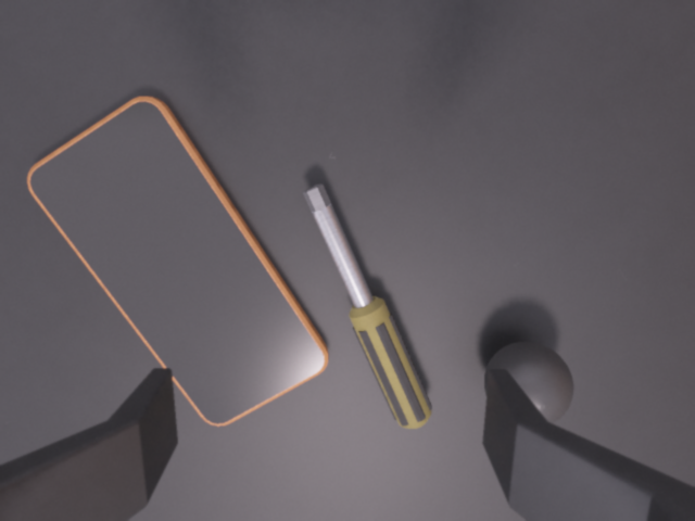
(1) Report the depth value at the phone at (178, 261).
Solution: Somewhere near 24.7 cm.
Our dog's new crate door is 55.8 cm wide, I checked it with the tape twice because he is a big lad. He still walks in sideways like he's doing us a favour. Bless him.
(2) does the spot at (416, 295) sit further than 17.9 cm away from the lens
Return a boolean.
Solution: true
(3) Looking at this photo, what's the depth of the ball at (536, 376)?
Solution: It's about 23.4 cm away.
